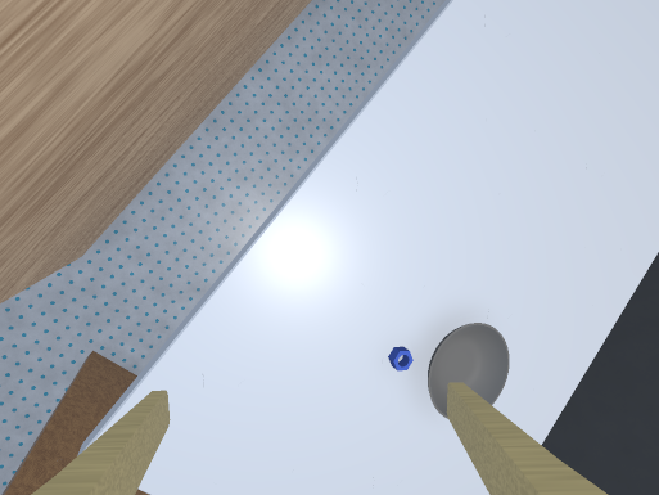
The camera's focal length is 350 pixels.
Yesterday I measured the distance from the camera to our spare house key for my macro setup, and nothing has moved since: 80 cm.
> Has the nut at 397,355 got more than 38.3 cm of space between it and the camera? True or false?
True
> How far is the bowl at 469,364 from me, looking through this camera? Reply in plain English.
The bowl at 469,364 is at a depth of 52 cm.
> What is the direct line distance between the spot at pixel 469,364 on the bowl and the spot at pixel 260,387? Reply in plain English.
The 3D distance between the spot at pixel 469,364 on the bowl and the spot at pixel 260,387 comes to 29.9 cm.
